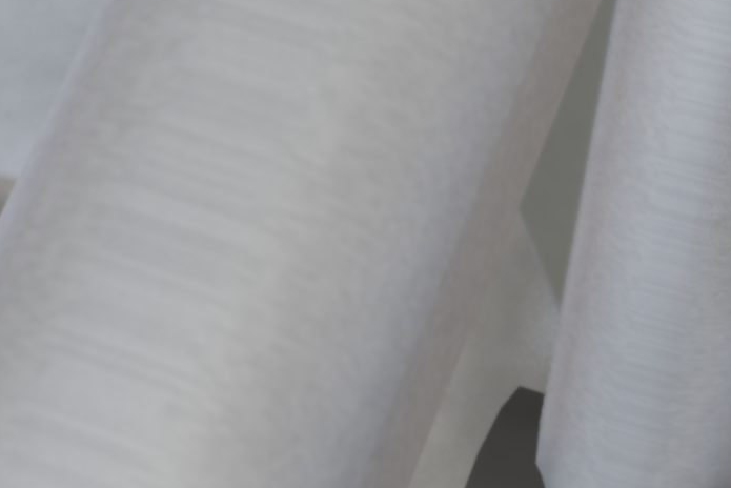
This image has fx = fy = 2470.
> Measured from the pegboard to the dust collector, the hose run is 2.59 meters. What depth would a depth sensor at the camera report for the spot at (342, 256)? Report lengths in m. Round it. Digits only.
0.22
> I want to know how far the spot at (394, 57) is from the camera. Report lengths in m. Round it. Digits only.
0.23
